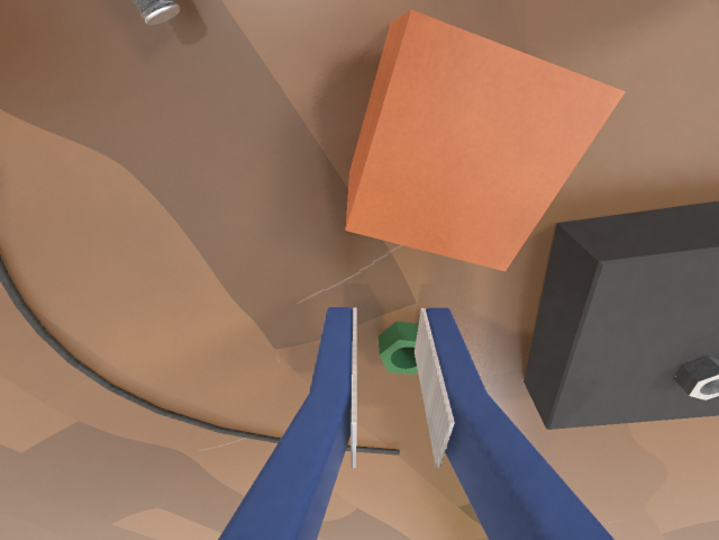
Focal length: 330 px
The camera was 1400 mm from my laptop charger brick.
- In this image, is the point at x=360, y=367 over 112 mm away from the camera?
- Yes.
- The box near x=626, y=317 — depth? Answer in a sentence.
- The z-distance from the camera to the box near x=626, y=317 is 97 mm.
